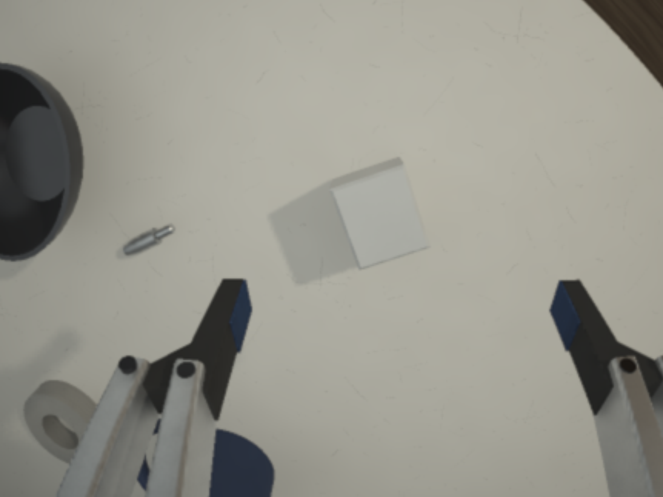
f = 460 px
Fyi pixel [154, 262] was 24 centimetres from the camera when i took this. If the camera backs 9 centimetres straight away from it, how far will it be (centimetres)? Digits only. 33
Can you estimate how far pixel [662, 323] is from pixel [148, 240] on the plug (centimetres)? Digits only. 31
